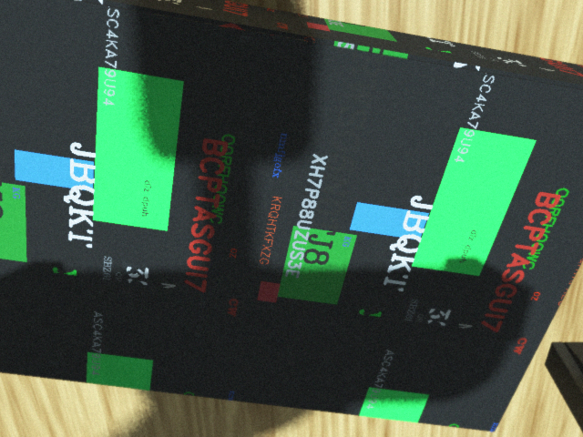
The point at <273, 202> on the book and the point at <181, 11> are 5.3 cm apart.
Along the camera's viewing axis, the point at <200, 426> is 24 cm out.
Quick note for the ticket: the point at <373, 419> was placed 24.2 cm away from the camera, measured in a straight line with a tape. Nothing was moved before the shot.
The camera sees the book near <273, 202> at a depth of 16 cm.
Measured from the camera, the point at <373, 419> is 24.2 cm away.
